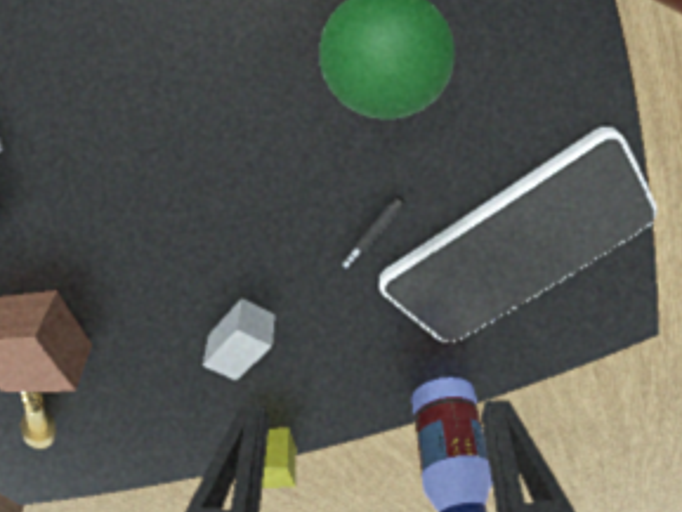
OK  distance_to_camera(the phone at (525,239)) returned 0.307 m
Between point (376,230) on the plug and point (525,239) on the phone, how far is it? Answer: 0.094 m
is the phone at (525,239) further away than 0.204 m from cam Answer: Yes
